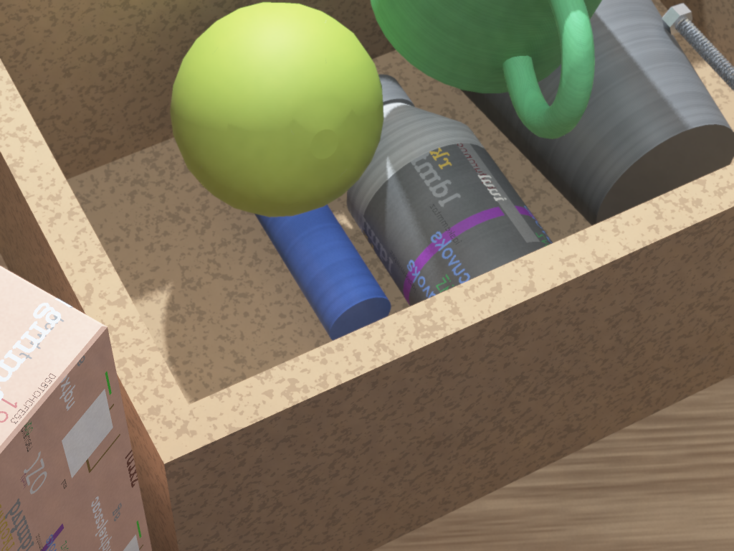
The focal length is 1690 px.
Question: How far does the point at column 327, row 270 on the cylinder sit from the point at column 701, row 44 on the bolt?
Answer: I'd say 6 in.

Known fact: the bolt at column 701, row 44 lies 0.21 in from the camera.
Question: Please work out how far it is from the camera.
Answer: That 0.21 in doesn't fit this picture. I'd estimate 23.3 in.

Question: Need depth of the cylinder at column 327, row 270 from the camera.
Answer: Its depth is about 23.3 in.

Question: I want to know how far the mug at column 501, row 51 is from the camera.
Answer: The depth is 21.4 in.

